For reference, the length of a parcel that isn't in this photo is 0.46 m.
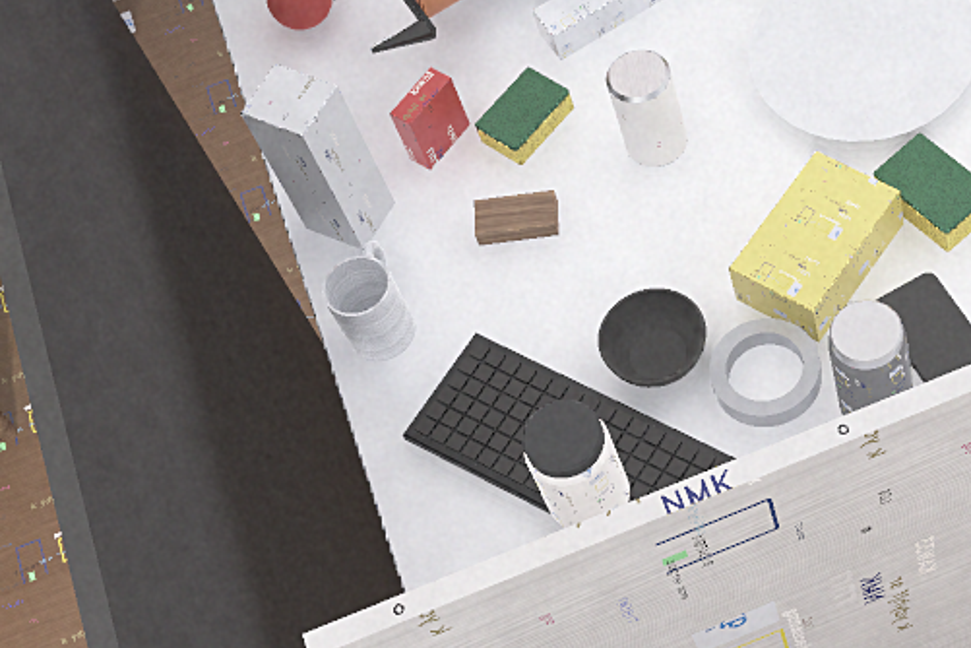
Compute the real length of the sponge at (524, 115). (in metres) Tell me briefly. The overall length of the sponge at (524, 115) works out to 0.1 m.
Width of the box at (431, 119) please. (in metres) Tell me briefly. The true width of the box at (431, 119) is 0.08 m.
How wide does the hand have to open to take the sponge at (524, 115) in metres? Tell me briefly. The sponge at (524, 115) has a width of 0.07 m.
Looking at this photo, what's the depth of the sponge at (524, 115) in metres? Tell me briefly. Measured from the camera, the sponge at (524, 115) is 2.22 m away.
